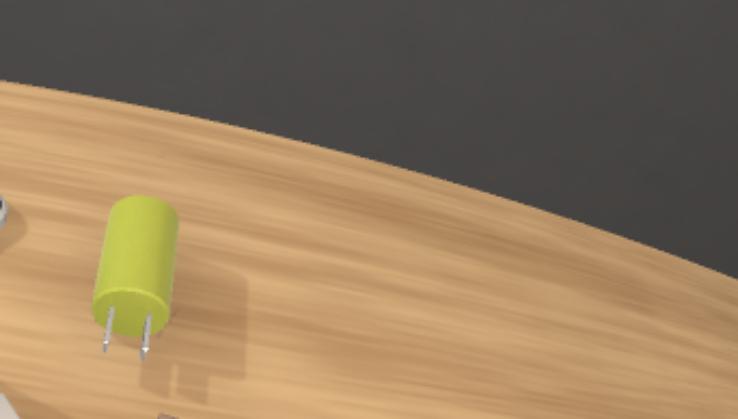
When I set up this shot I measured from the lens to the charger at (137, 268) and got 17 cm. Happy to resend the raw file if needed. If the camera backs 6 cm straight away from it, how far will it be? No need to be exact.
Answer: 23 cm
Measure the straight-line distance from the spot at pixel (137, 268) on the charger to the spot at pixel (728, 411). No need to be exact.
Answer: about 25 cm
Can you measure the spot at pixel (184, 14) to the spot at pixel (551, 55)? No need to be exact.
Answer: about 28 cm
